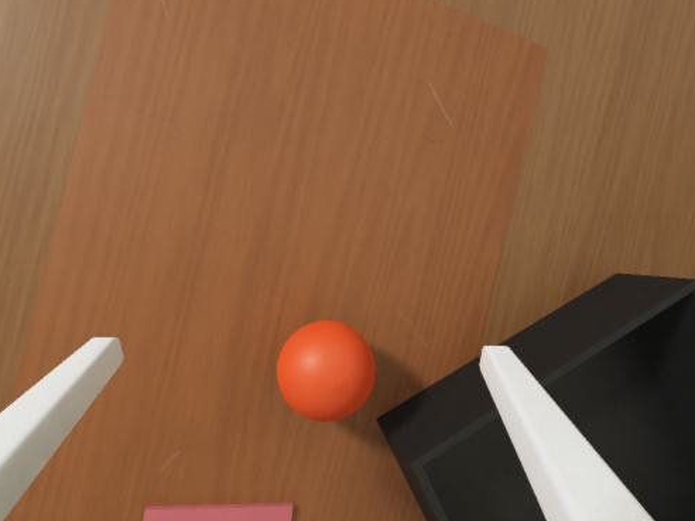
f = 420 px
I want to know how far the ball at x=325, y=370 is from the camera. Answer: 6.4 inches
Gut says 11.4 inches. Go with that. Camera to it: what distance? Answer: 6.4 inches
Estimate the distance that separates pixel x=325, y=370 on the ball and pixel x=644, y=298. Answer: 6.4 inches
